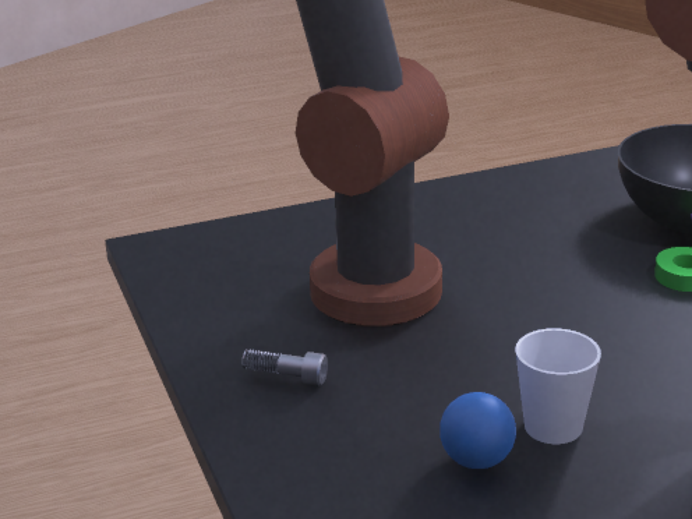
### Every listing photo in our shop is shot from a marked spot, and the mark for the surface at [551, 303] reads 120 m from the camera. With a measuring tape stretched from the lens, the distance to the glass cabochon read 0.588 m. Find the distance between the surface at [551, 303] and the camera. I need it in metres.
That 120 m doesn't fit this picture. I'd estimate 1.41 m.

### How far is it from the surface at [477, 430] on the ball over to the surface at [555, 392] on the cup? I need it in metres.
0.083 m.

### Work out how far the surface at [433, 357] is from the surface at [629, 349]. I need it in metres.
0.198 m.

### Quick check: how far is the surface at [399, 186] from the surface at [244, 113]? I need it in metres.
2.906 m.

